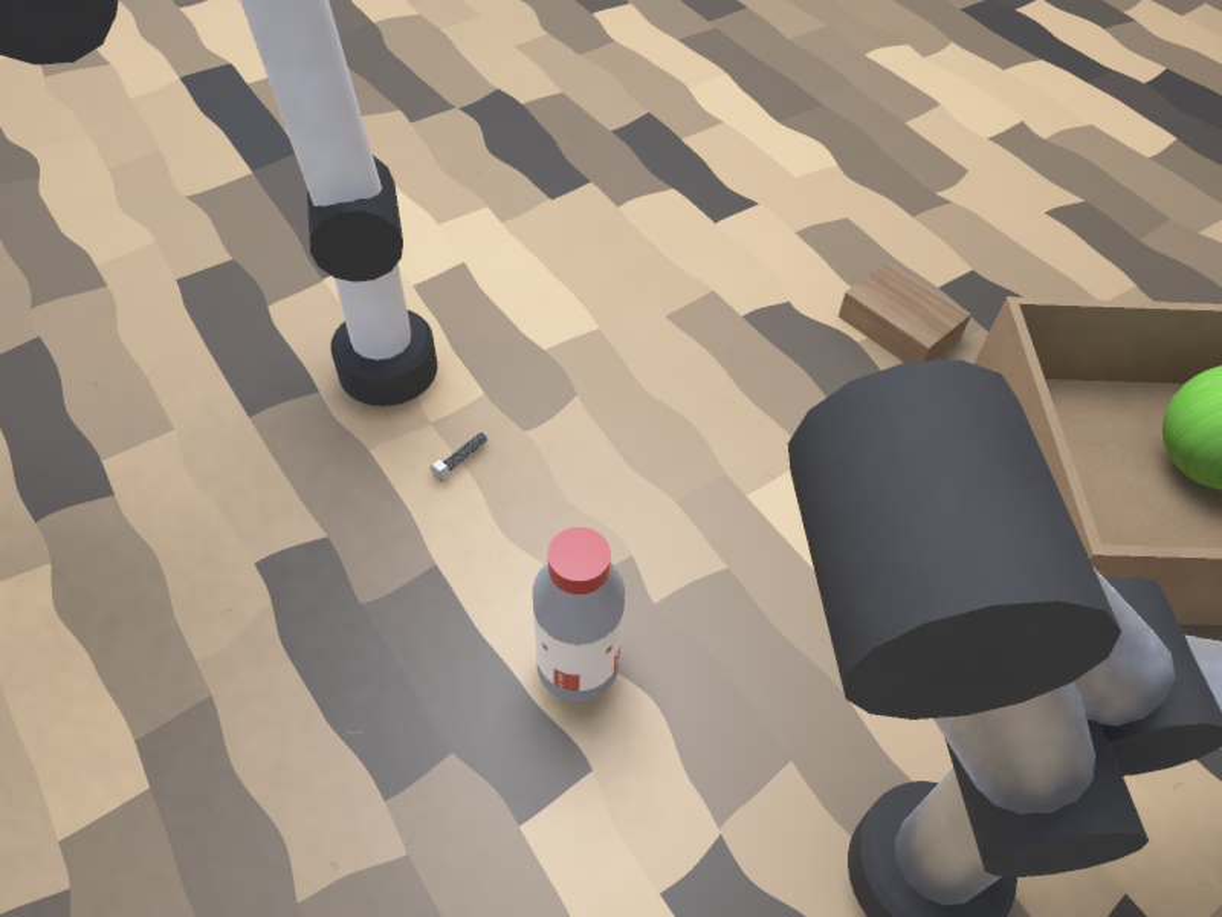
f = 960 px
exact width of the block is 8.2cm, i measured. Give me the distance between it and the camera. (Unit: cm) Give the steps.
True size = 8.2 cm, as given
Edges: (855, 285), (950, 346)
Apparent size = √((950 - 855)² + (346 - 285)²) = 113 px
Distance = focal length · true size / apparent size = 960 · 8.2 / 113 = 69.7 cm
